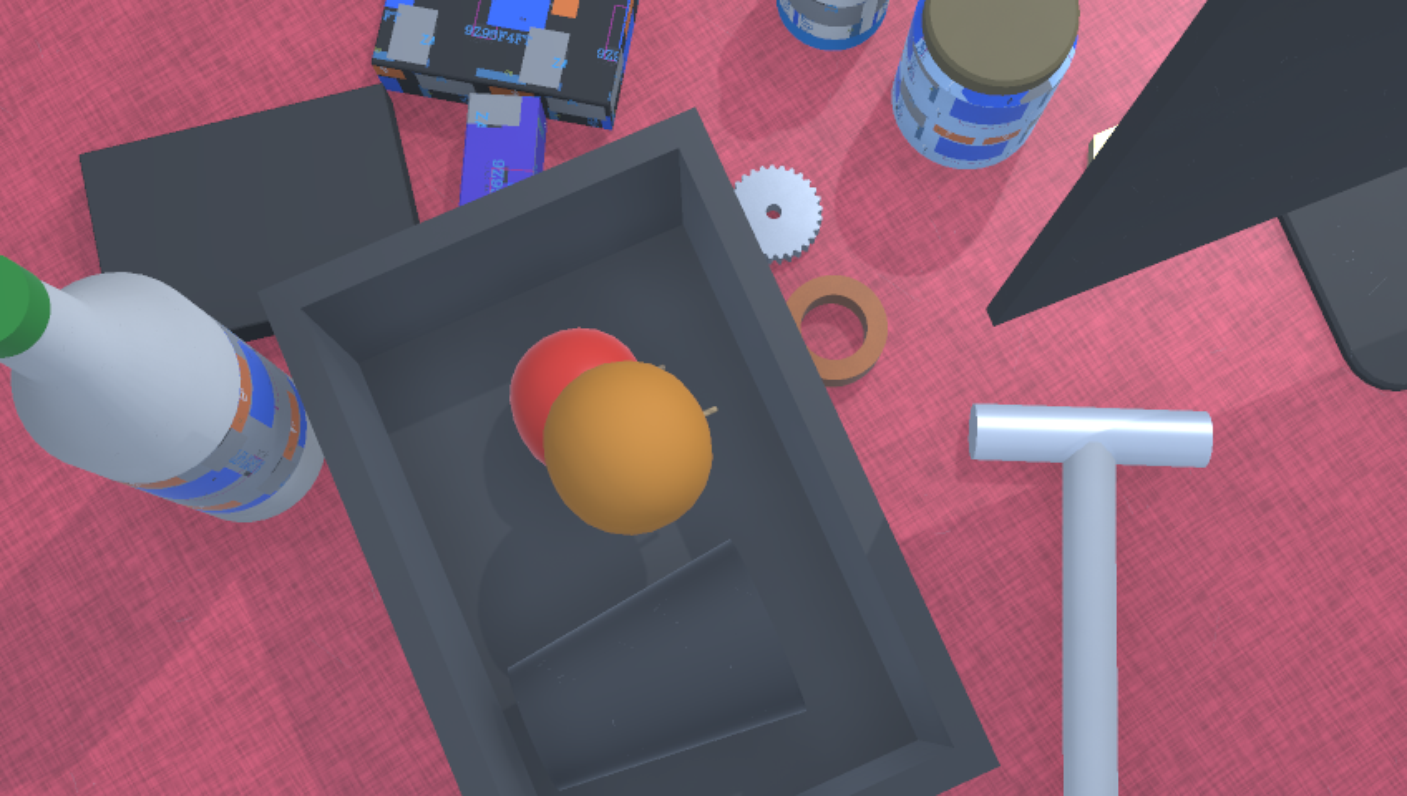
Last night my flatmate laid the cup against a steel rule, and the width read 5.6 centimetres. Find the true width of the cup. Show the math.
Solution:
Physical span = 5.6 cm, as given
So the width is 5.6 cm.
